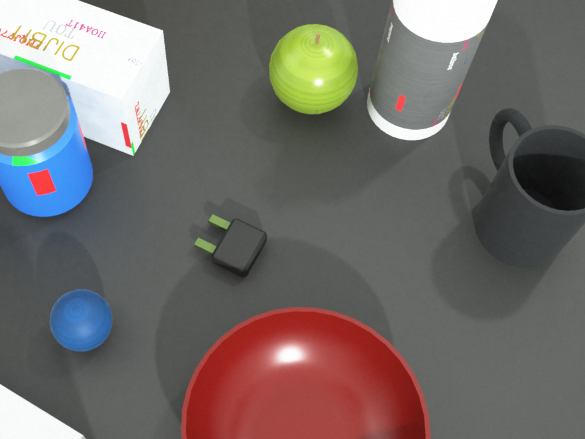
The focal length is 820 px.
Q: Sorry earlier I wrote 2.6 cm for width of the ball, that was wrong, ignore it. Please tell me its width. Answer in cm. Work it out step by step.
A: Distance ≈ 55.4 cm
Edge pixels: (50, 320), (112, 320)
Span in pixels = 112 - 50 = 62 px
Actual span = distance × span in pixels / focal length = 55.4 × 62 / 820 = 4.2 cm
